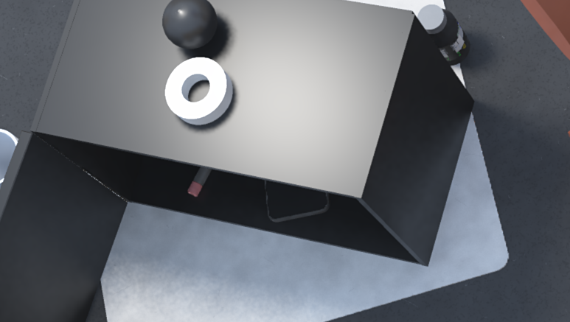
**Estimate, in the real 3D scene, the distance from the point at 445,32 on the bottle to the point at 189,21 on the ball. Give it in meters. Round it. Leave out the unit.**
0.3

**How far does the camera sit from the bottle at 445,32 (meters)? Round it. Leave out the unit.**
2.1

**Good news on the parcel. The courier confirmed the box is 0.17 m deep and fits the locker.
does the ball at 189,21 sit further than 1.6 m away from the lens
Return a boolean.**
True

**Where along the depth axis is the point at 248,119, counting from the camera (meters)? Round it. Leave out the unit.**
1.9

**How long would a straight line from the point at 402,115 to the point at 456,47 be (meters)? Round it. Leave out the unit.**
0.2

